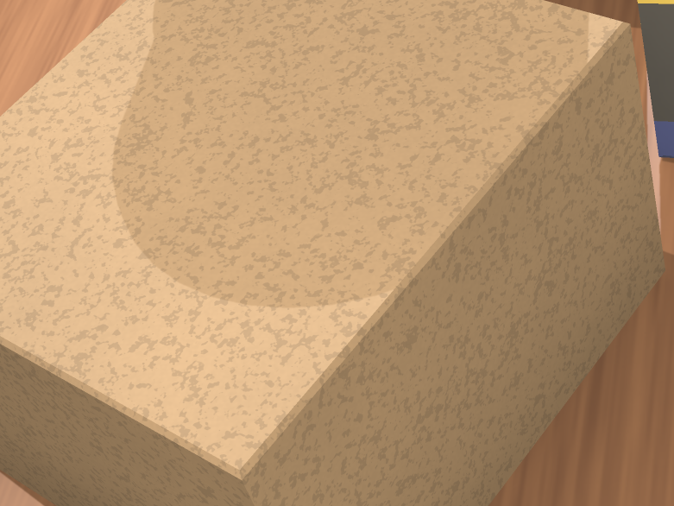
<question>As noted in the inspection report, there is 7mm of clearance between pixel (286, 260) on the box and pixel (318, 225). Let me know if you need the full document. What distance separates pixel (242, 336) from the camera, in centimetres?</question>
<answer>20 cm</answer>
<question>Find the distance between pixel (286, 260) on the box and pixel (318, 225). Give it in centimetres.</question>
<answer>0.7 cm</answer>
